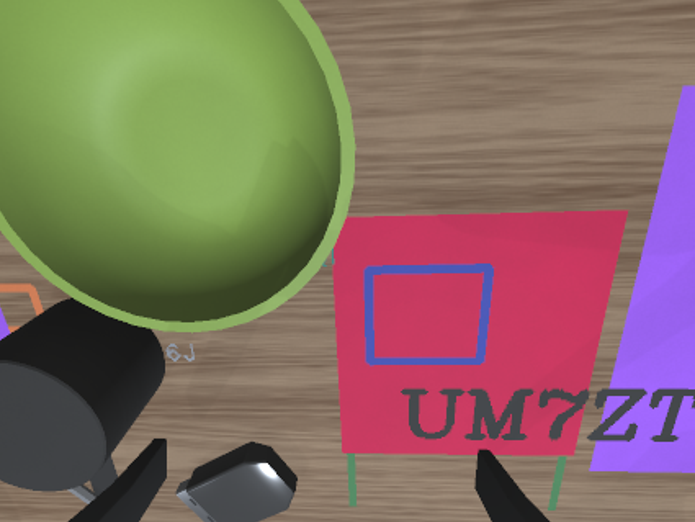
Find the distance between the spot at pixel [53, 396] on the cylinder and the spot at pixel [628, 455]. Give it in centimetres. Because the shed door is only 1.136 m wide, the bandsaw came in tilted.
18.6 centimetres.

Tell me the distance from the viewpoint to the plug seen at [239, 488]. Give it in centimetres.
14.9 centimetres.

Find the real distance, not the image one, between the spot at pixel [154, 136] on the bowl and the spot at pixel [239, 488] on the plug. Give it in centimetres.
12.3 centimetres.

